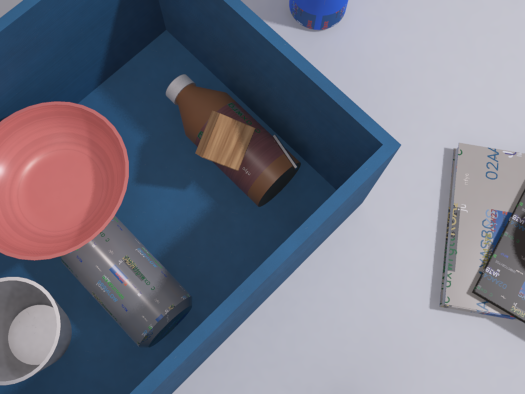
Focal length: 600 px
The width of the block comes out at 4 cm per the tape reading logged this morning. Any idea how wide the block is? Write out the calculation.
True size = 4.0 cm (from the question)
No estimate is needed, so the answer is 4.0 cm.
